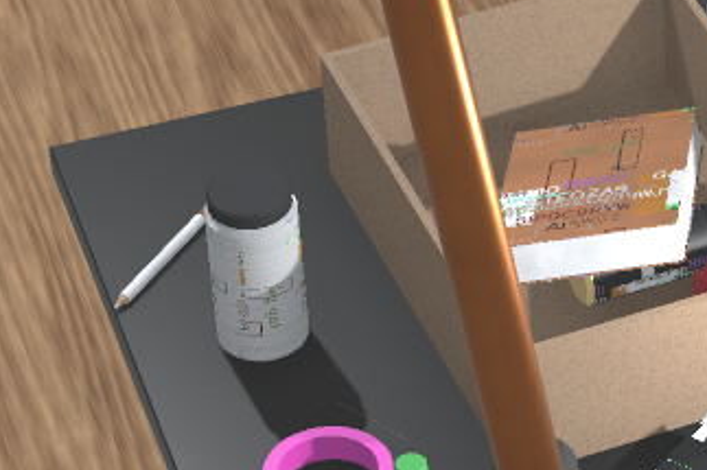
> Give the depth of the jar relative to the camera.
About 3.69 metres
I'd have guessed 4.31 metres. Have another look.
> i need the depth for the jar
About 3.69 metres
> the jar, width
About 0.07 metres
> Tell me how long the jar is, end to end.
About 0.16 metres
